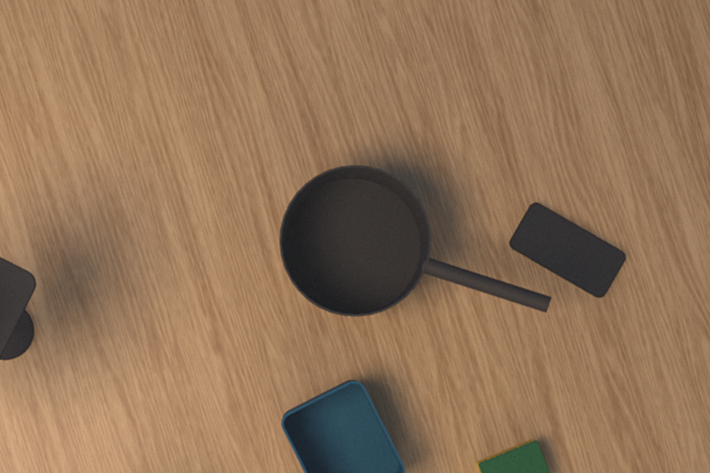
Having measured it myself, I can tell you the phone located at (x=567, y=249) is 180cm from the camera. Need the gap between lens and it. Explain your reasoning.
Depth = 180.0 cm (your figure)
Answer: 180.0 cm
